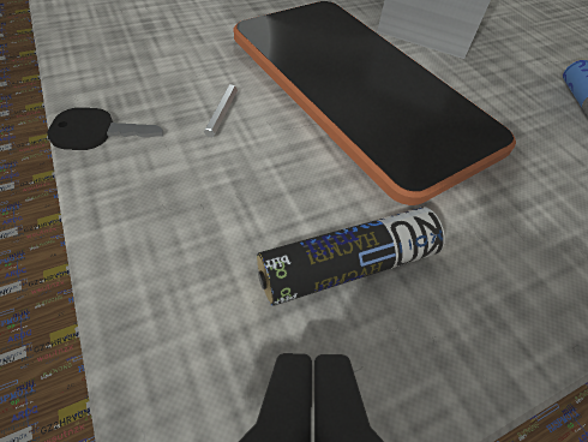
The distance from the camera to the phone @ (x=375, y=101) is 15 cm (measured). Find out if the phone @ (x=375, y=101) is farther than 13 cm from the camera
yes
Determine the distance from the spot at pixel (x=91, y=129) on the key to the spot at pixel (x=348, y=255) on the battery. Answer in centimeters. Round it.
10
